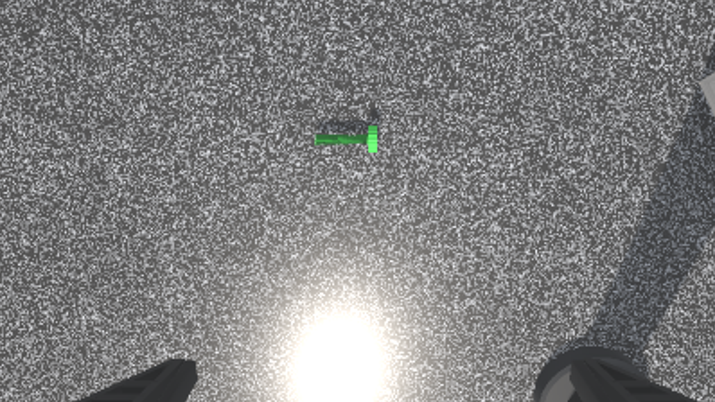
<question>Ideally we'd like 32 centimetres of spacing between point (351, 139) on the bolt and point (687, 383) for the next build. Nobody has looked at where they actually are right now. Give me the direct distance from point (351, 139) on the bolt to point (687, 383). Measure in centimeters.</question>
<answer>34.8 cm</answer>
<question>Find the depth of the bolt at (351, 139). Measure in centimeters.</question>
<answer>36 cm</answer>
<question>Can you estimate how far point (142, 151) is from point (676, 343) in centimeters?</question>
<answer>45.1 cm</answer>
